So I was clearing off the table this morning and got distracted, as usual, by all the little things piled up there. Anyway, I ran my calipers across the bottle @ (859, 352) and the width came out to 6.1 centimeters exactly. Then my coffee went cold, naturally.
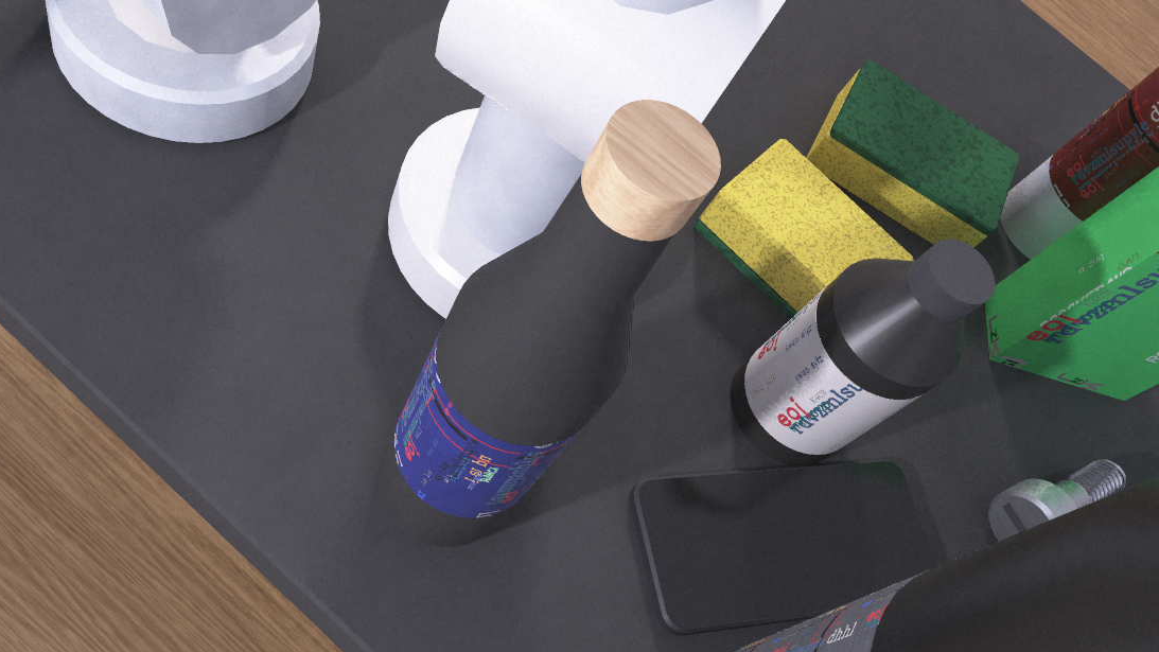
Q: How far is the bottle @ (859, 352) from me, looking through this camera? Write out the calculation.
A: Real span ≈ 6.1 cm, as given
Opposite edges: (825, 287), (903, 405)
Span in pixels = √((903 - 825)² + (405 - 287)²) = 141 px
Focal length ≈ 1010 px
Depth = focal length × real span / span in pixels = 1010 × 6.1 / 141 = 43.7 cm
